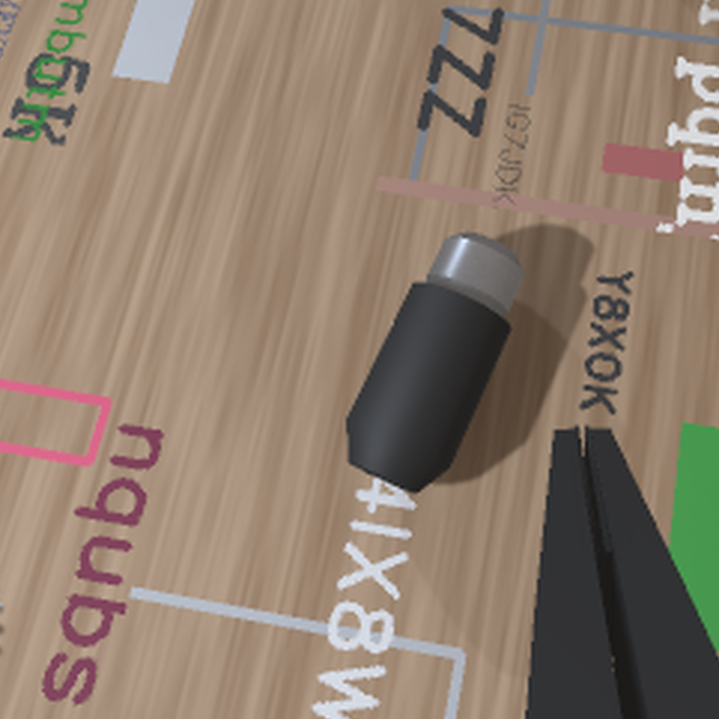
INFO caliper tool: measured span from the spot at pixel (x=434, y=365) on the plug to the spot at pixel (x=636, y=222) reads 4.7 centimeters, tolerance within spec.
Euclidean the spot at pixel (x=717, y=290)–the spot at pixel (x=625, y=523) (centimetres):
8
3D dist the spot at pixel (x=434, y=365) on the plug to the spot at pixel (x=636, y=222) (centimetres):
4.7
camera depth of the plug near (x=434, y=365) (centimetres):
15.9
